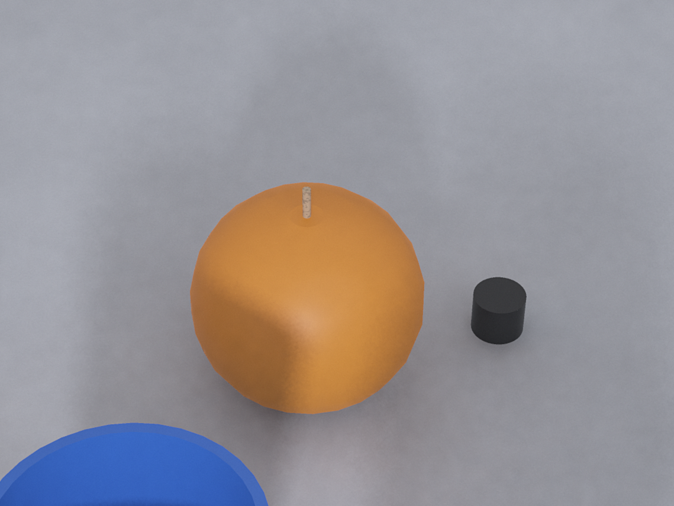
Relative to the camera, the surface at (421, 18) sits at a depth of 696 mm.
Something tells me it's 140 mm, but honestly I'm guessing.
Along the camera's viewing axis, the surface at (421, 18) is 696 mm out.
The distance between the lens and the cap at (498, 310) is 544 mm.
